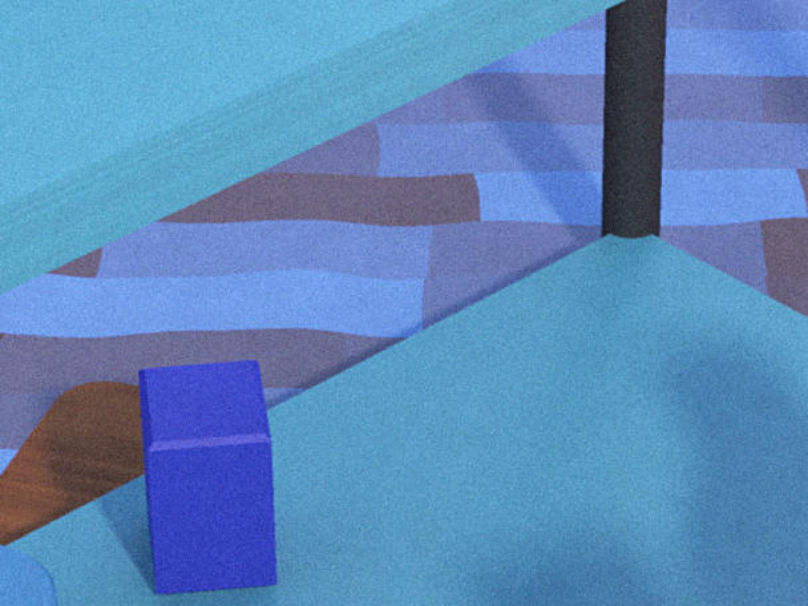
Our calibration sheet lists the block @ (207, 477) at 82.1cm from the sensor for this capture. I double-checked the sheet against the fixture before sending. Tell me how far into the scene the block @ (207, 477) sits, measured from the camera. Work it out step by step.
Depth = 82.1 cm (as stated)
No estimate is needed, so the answer is 82.1 cm.
